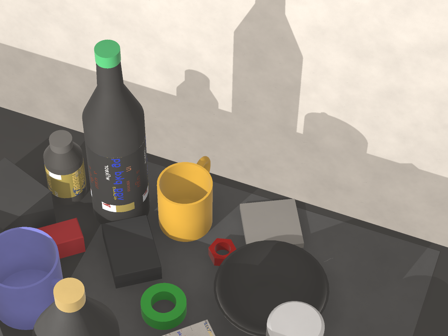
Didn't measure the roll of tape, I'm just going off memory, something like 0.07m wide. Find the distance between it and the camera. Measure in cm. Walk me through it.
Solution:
Physical size ≈ 5.6 cm
Edge pixels: (141, 306), (186, 306)
Apparent size = 186 - 141 = 45 px
Focal length ≈ 1180 px
Depth = focal length · physical size / apparent size = 1180 · 5.6 / 45 = 146.8 cm
